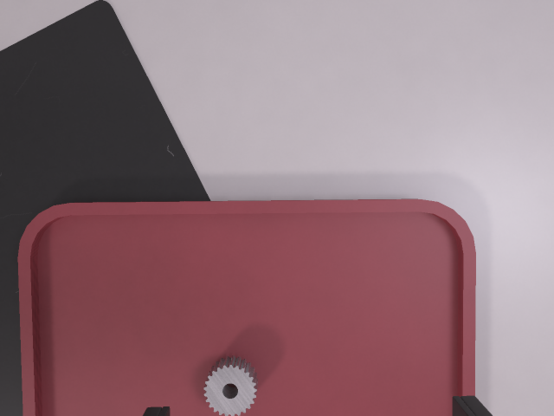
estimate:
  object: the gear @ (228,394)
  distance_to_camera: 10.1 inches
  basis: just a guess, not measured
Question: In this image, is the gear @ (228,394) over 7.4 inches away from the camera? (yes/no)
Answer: Yes

